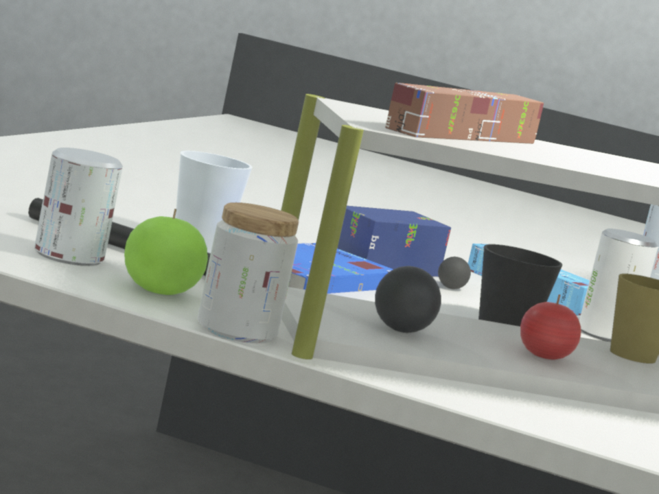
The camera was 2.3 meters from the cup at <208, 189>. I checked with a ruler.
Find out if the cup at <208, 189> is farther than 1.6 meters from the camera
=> yep
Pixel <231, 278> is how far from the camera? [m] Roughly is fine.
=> around 1.9 meters
